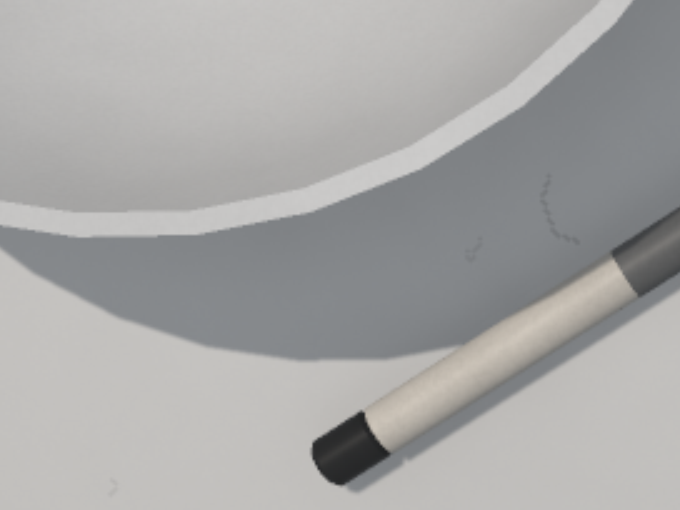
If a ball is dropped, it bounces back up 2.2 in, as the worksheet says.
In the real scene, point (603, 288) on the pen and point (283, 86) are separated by 2.3 in, point to point.
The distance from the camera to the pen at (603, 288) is 9 in.
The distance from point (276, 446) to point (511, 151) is 2.5 in.
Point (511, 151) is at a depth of 9.3 in.
